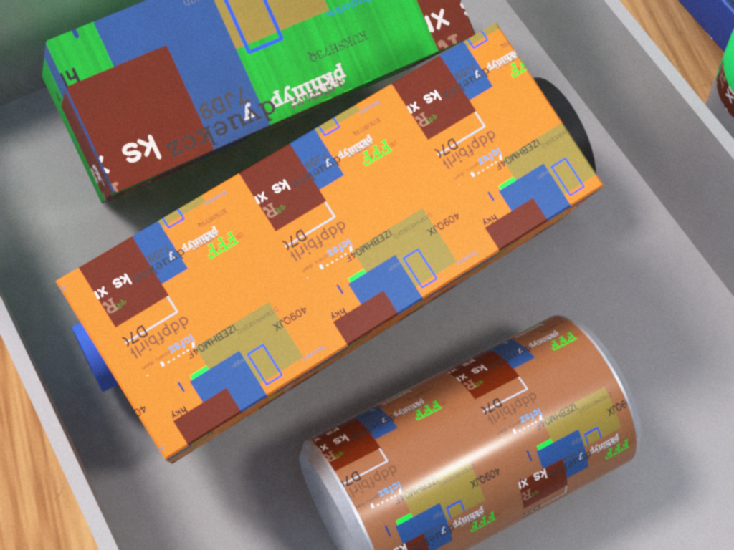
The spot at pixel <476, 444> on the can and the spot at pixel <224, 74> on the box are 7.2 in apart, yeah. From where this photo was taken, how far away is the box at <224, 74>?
Roughly 21.2 in.
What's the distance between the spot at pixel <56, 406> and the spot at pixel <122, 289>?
Roughly 5.1 in.
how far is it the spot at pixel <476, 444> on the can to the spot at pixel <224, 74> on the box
7.2 in.
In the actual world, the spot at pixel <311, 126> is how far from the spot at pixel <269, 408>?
Roughly 5.9 in.
